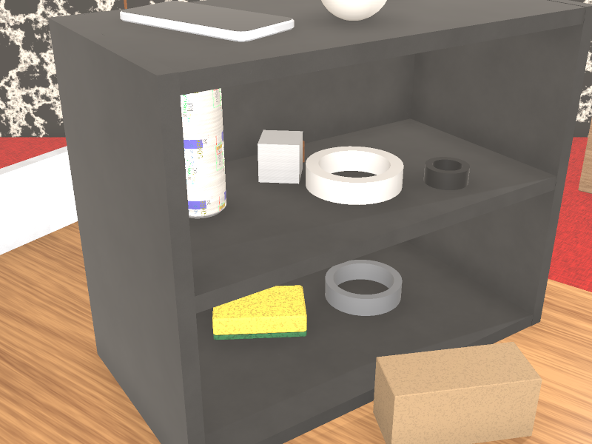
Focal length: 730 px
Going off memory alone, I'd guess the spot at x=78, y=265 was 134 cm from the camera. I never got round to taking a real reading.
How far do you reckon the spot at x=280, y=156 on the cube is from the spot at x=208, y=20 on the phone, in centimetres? 19.1 cm
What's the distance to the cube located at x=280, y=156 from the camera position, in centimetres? 77.5 cm
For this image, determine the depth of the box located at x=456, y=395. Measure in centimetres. 68.1 cm
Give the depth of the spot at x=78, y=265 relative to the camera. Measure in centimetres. 102.6 cm
